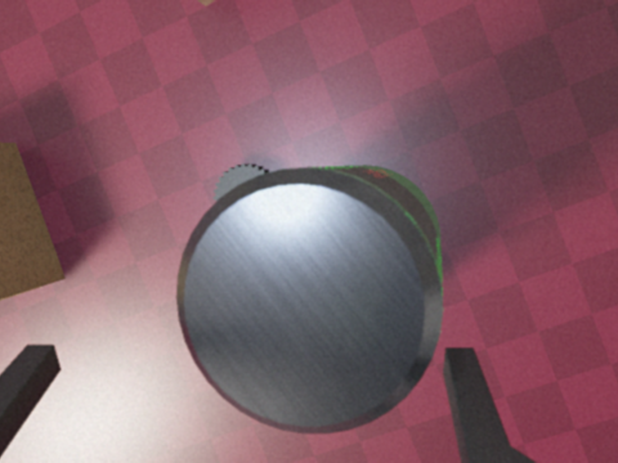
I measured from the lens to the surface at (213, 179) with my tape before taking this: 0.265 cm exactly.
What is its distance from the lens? That 0.265 cm doesn't fit this picture. I'd estimate 0.265m.
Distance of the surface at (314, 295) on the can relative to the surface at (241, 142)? Around 0.142m.
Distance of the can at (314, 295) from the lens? 0.134m from the camera.
